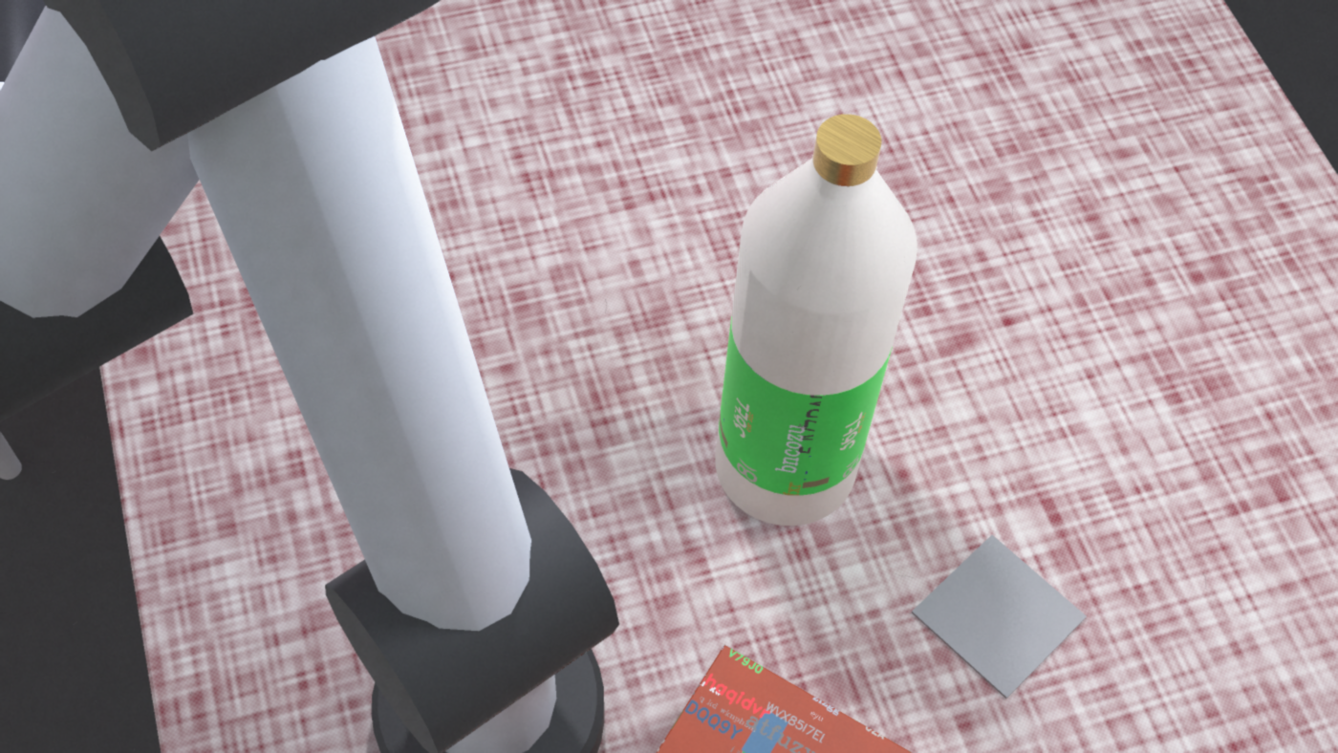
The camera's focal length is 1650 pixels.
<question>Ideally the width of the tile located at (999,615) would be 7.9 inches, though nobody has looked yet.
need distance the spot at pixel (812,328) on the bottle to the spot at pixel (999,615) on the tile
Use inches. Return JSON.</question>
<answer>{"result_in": 10.2}</answer>
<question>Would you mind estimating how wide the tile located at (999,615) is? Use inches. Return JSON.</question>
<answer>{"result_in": 2.8}</answer>
